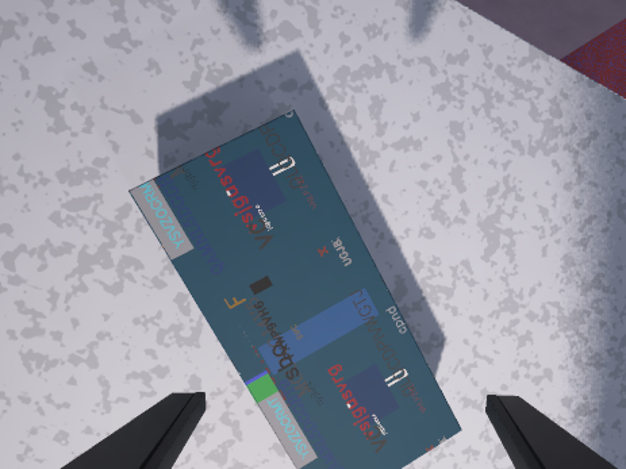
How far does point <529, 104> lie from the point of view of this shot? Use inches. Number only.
10
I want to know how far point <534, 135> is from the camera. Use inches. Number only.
10
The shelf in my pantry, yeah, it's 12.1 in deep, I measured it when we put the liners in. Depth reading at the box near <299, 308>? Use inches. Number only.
7.7
